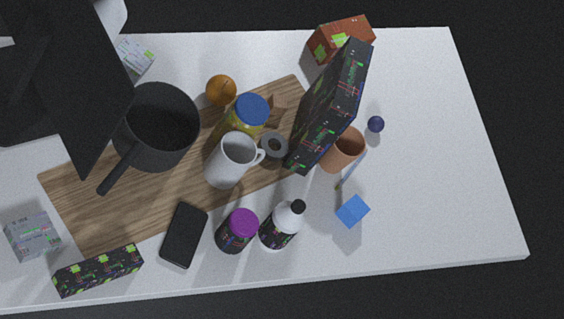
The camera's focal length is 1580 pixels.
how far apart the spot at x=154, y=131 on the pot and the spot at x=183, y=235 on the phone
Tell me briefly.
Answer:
25 cm
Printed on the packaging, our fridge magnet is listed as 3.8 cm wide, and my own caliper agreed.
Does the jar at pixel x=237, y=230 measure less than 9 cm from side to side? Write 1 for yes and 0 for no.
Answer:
1
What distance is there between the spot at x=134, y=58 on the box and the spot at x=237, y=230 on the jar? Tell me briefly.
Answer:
Close to 45 cm.
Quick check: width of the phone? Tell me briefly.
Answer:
Roughly 7 cm.
